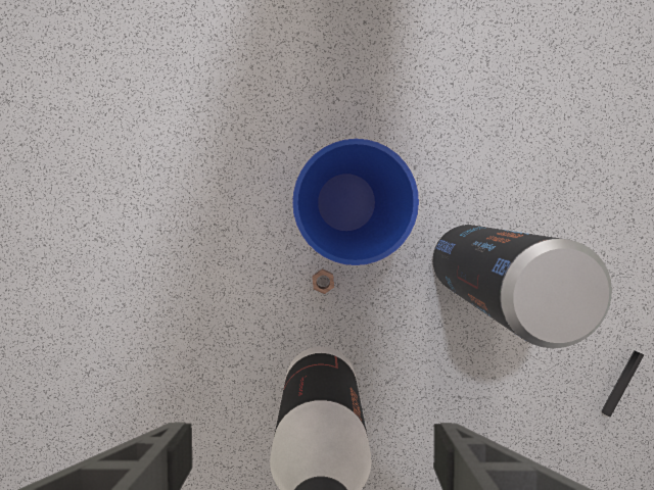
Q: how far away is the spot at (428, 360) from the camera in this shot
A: 34.1 centimeters
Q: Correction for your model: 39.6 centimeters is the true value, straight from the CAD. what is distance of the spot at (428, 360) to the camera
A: 39.6 centimeters
